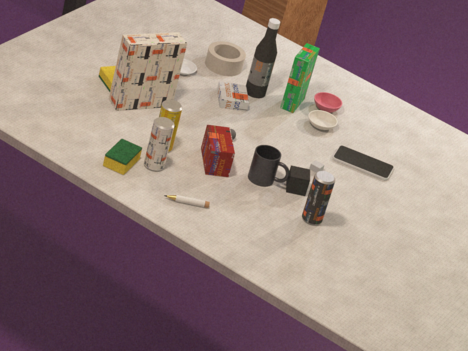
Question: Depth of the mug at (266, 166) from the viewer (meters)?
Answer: 3.9 m

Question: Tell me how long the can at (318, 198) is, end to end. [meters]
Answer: 0.14 m

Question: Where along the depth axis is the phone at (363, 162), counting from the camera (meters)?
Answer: 4.12 m

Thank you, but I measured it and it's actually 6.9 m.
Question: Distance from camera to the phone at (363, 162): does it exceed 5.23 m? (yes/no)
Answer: yes

